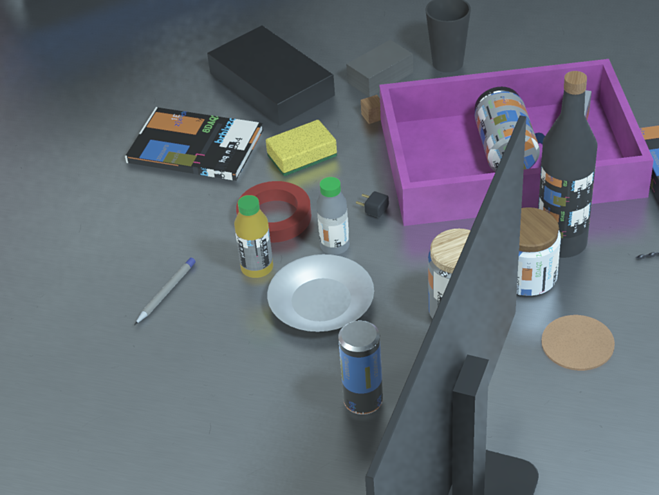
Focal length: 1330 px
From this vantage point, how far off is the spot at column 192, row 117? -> 7.3 ft
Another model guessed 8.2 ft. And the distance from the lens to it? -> 7.3 ft
